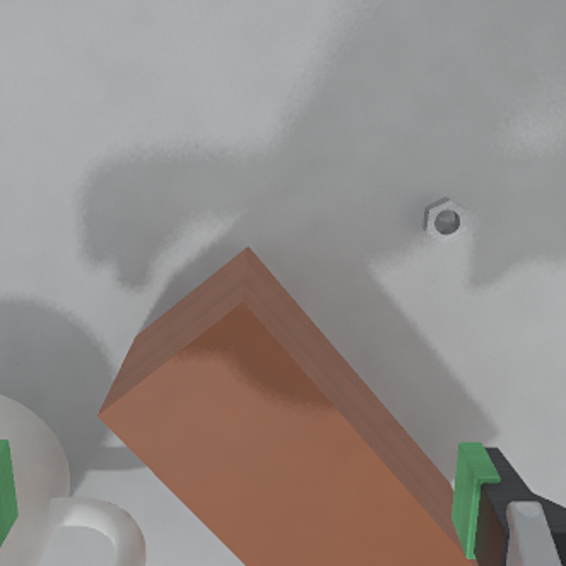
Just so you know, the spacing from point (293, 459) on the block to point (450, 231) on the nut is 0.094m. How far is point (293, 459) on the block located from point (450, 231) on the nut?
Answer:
0.094m
